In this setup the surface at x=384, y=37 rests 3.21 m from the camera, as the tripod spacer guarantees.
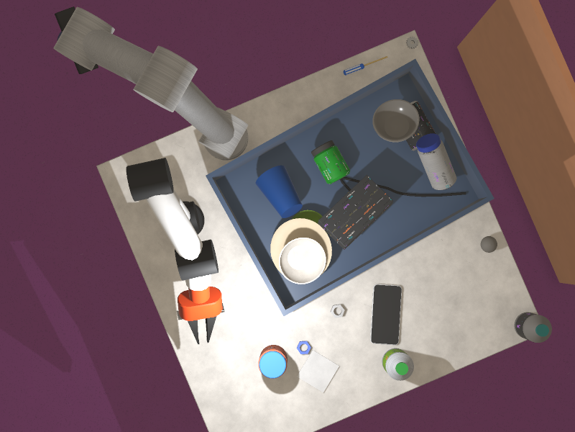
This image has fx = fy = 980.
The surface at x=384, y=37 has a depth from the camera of 3.21 m.
